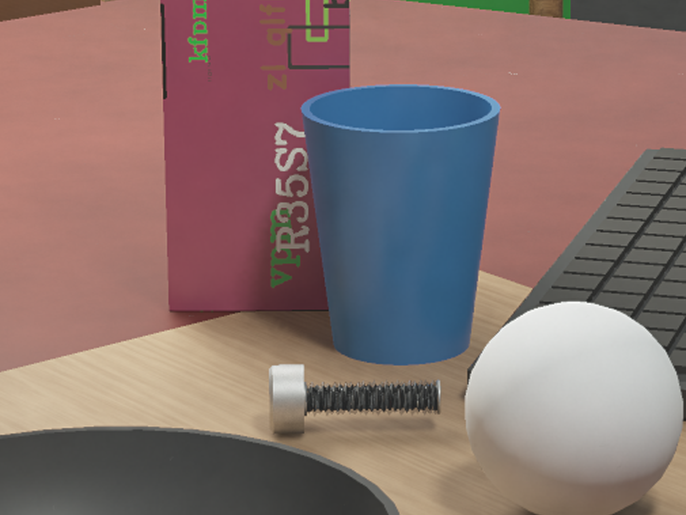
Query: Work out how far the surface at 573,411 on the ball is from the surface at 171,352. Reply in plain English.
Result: The Euclidean distance from the surface at 573,411 on the ball to the surface at 171,352 measures 23.4 centimetres.
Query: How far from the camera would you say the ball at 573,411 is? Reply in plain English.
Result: Seen from the camera, the ball at 573,411 lies at a depth of 86 centimetres.
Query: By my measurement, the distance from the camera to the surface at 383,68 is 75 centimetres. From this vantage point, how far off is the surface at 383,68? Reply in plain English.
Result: The scene depth at the surface at 383,68 is 75 centimetres.
